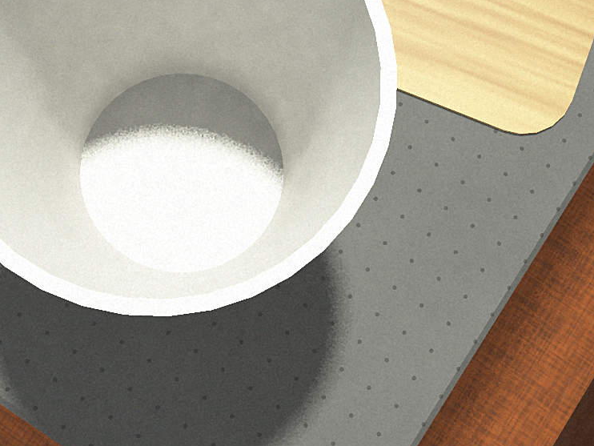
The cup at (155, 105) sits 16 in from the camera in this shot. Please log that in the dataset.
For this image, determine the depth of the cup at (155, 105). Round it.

16 in

